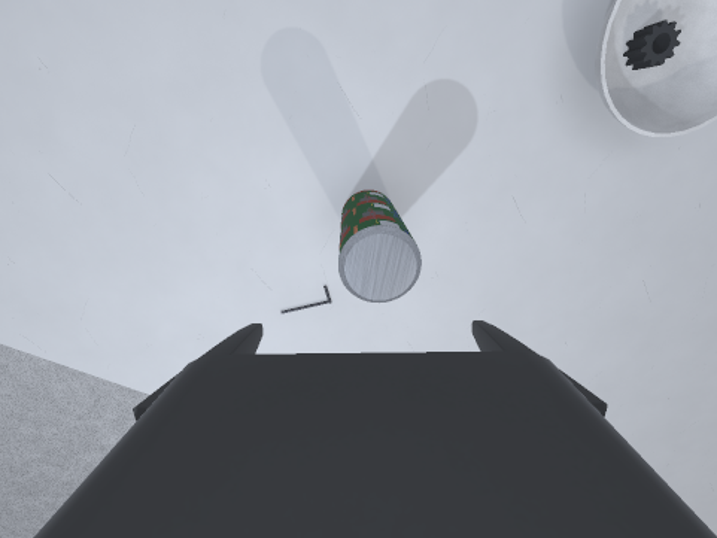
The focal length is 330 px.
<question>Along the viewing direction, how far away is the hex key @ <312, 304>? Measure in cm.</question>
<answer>36 cm</answer>
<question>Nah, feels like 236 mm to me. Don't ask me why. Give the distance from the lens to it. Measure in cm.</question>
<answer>36 cm</answer>
